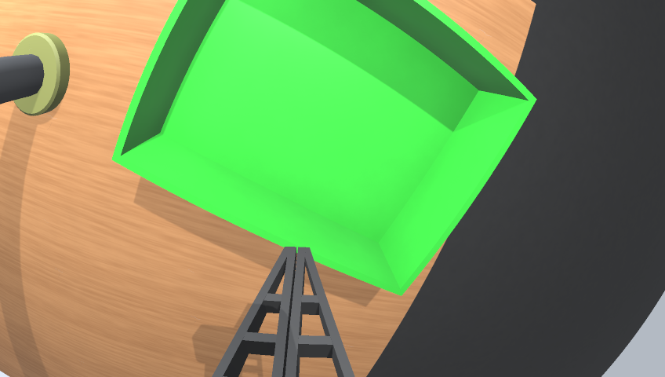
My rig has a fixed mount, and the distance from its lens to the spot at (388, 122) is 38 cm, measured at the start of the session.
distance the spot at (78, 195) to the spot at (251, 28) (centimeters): 33.8
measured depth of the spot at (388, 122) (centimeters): 38
